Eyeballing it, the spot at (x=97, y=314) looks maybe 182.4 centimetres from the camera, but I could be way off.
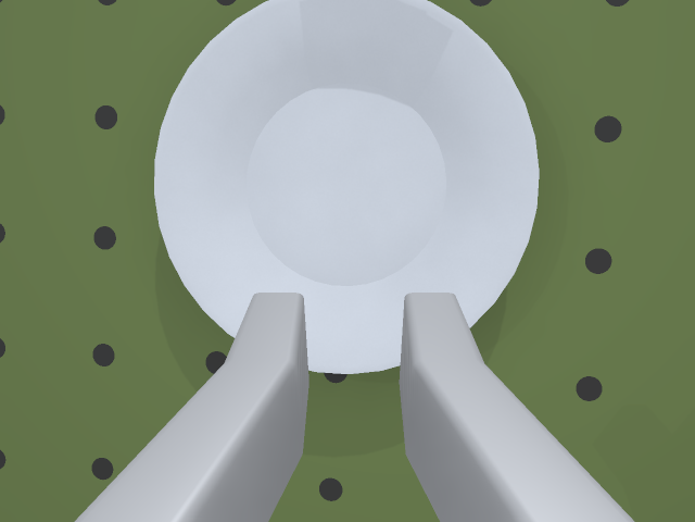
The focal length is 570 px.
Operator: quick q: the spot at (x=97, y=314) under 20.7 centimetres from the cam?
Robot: no
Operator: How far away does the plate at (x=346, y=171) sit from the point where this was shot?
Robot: 23.1 centimetres
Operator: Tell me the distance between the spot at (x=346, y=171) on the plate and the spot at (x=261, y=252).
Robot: 4.8 centimetres
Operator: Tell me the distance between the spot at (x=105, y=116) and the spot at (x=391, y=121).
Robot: 12.2 centimetres
